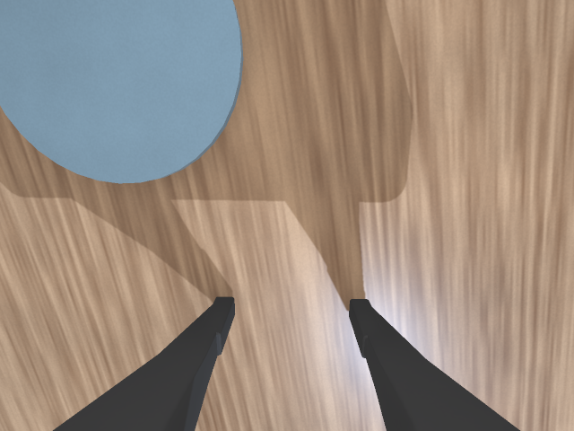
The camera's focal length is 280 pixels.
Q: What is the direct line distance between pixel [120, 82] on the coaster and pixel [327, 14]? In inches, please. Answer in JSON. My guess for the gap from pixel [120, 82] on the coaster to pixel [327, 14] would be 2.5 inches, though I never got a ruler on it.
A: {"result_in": 2.9}
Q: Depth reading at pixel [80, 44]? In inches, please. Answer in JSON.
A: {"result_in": 3.6}
